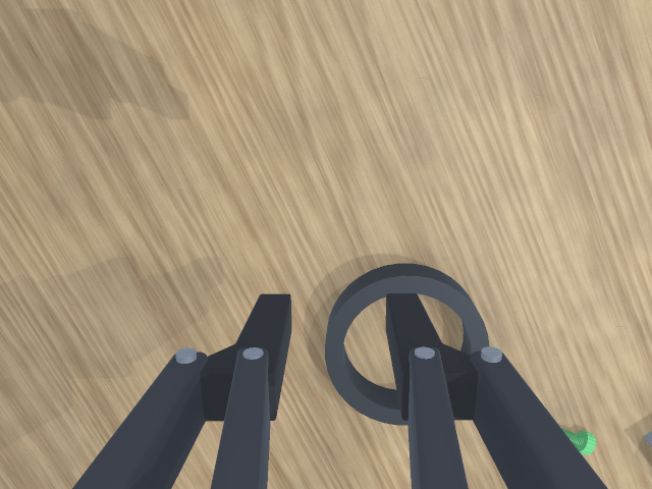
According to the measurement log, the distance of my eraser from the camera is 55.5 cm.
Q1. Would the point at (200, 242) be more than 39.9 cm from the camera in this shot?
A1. No

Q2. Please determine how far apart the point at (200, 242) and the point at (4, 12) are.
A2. 16.5 cm

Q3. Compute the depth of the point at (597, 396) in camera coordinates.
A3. 35.6 cm

